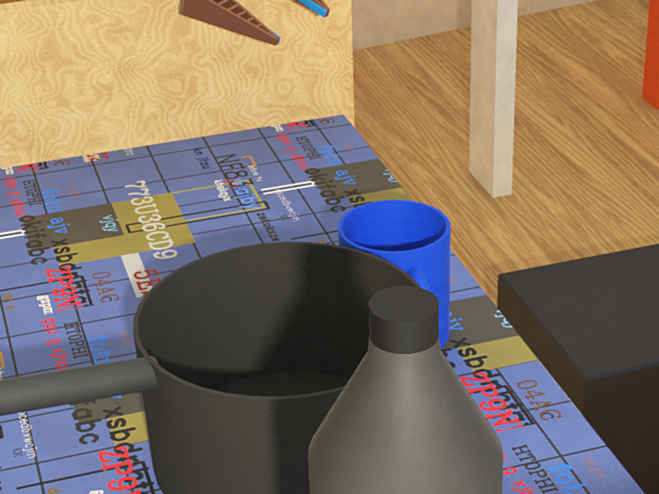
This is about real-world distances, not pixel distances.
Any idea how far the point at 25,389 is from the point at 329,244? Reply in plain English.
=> 268 millimetres or so.
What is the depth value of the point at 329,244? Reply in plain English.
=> Maybe 1081 millimetres.
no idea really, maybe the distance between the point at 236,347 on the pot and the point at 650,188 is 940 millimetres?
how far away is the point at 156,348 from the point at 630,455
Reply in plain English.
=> It comes to 1346 millimetres.
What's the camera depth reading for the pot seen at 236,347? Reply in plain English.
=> Depth: 1116 millimetres.
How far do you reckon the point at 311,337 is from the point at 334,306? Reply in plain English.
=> I'd say 35 millimetres.
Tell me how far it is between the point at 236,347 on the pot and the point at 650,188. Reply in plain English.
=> Just about 2225 millimetres.
